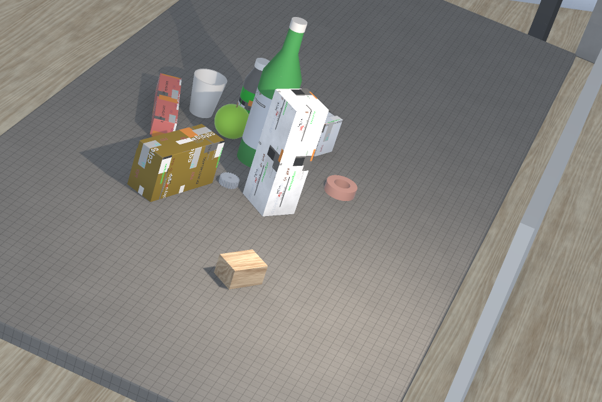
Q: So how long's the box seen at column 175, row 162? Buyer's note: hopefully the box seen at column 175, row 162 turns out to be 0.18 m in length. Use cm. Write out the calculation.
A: Distance ≈ 277.1 cm
Edges: (130, 175), (222, 150)
Span in the image = √((222 - 130)² + (175 - 150)²) = 95 px
Focal length ≈ 1540 px
True span = distance × span in the image / focal length = 277.1 × 95 / 1540 = 17.1 cm
